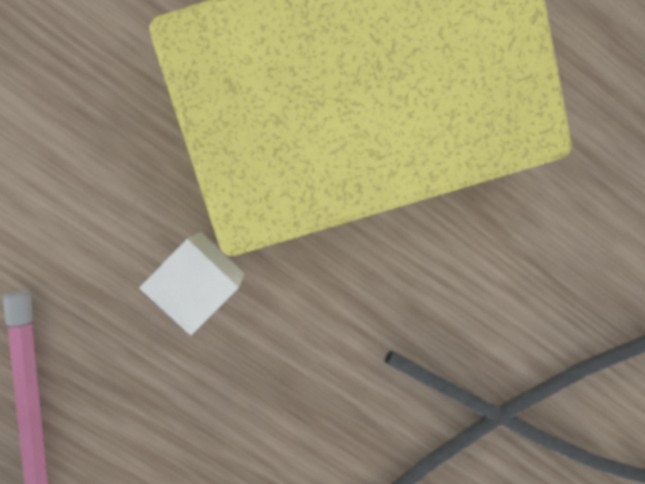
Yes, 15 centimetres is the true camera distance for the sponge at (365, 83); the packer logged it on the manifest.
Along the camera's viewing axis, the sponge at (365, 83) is 15 centimetres out.
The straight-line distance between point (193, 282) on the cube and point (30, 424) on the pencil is 10.6 centimetres.
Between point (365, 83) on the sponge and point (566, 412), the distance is 18 centimetres.
